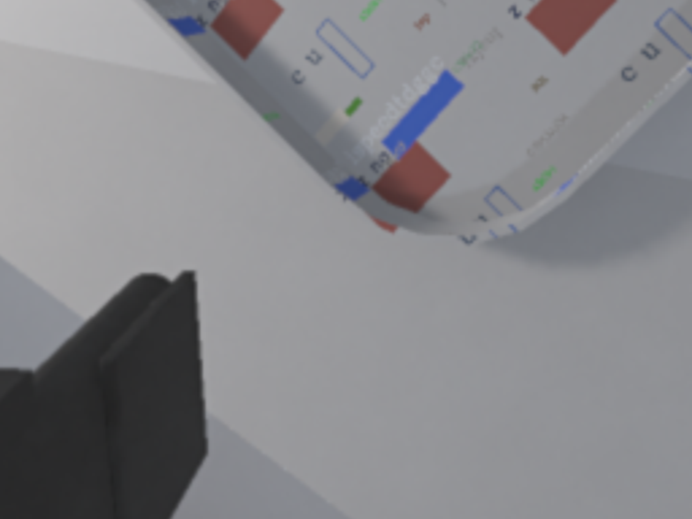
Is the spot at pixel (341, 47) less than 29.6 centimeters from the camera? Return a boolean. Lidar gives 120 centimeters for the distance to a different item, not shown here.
False
